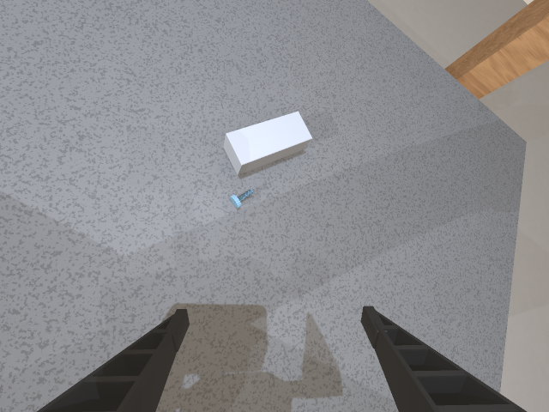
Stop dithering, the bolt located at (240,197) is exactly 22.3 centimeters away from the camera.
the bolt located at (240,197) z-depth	22.3 centimeters.
